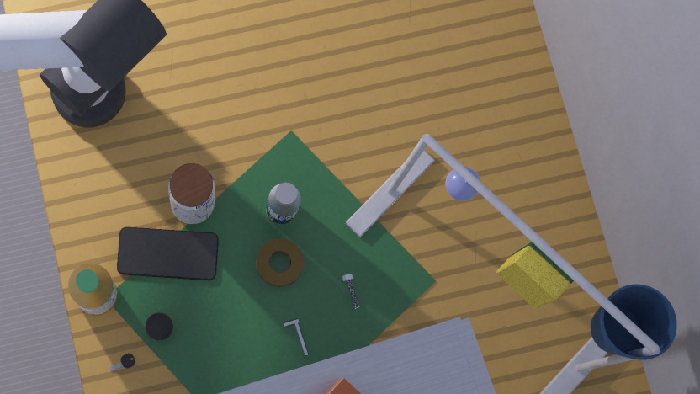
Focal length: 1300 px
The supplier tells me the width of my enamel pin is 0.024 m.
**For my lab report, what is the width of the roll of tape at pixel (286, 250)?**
The roll of tape at pixel (286, 250): about 0.07 m.

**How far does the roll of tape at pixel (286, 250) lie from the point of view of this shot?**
About 1.87 m from the camera.

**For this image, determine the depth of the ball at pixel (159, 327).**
Maybe 1.83 m.

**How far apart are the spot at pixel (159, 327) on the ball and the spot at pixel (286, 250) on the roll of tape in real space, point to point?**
Looks like 0.21 m.

